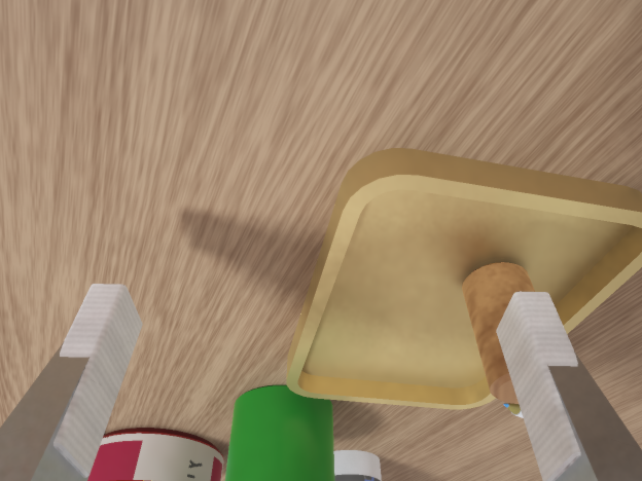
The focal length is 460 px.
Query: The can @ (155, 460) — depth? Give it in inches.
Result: 10.2
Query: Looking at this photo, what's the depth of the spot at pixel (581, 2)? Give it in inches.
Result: 4
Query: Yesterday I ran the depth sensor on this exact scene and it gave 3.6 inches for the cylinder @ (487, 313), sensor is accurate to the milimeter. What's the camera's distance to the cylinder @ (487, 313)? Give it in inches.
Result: 3.6
